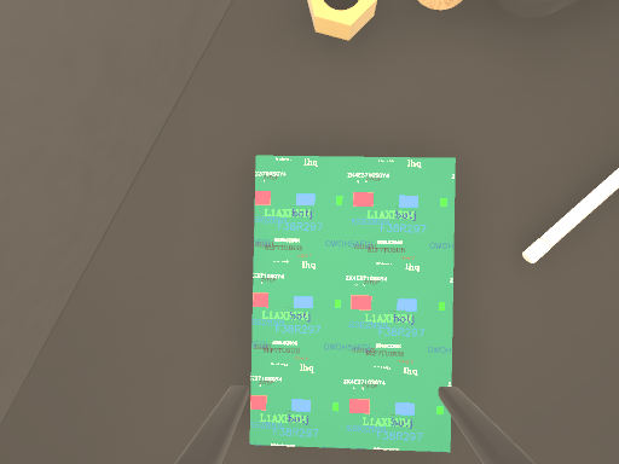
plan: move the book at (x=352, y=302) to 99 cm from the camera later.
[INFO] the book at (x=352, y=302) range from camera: 25.8 cm
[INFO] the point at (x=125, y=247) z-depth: 28.3 cm
